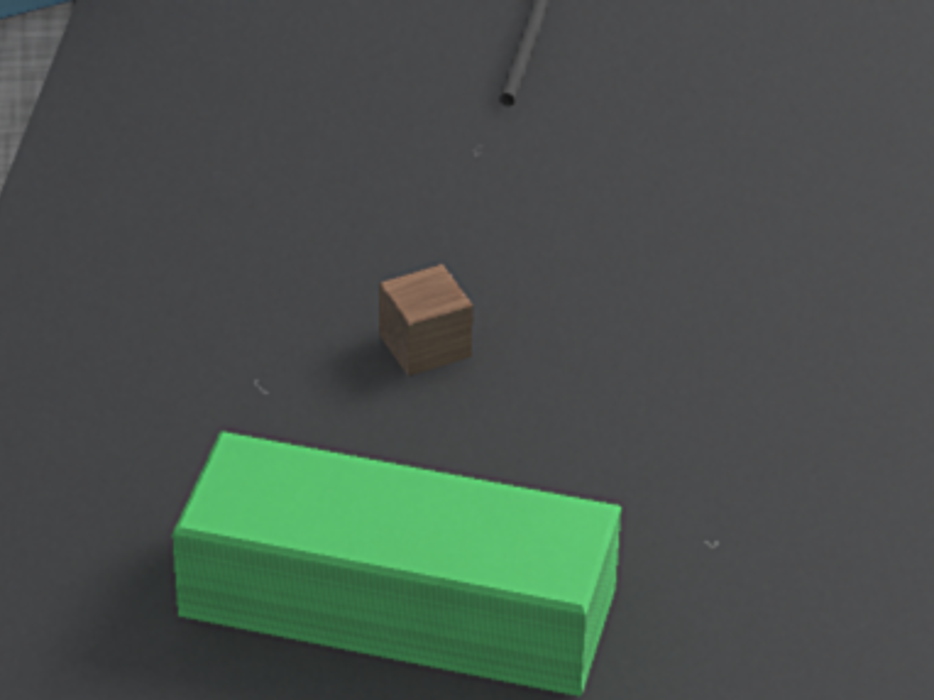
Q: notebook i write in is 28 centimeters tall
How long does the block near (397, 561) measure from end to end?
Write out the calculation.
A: Depth ~ 81.7 cm
Opposite edges: (182, 517), (609, 603)
Size in the image = sqrt((609 - 182)**2 + (603 - 517)**2) = 436 px
Focal length ~ 3090 px
Real size = depth * size in the image / focal length = 81.7 * 436 / 3090 = 11.5 cm
